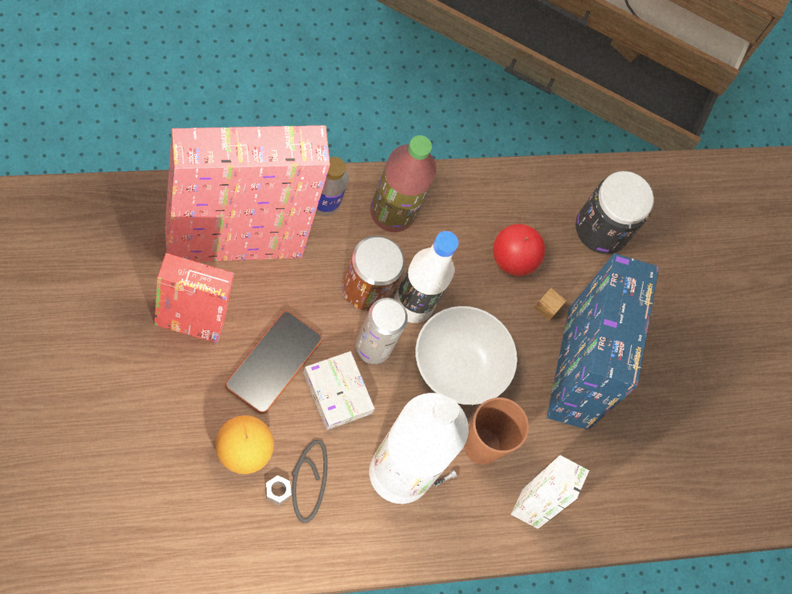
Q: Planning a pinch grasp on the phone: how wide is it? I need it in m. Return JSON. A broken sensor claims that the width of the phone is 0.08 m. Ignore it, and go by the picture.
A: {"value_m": 0.07}
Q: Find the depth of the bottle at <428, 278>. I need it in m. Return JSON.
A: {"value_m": 1.95}
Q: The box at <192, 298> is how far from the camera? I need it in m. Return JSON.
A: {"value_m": 1.89}
